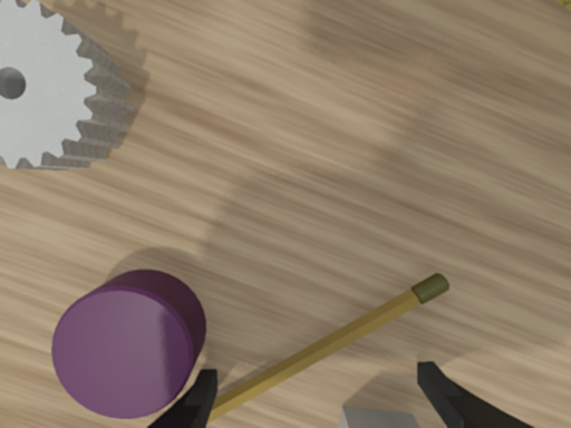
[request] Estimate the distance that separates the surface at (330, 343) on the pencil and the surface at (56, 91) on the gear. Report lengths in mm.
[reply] It's about 114 mm.
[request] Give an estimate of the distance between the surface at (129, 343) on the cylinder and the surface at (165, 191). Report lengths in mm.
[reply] 50 mm or so.
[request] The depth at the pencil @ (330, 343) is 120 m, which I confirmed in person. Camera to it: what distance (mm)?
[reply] 120 m can't be right. It looks like about 115 mm.
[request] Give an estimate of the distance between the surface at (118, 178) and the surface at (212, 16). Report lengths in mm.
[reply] approx 64 mm
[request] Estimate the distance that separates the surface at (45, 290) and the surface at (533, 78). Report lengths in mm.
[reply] About 188 mm apart.
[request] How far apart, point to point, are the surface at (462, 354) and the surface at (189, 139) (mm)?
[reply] About 128 mm, straight-line.
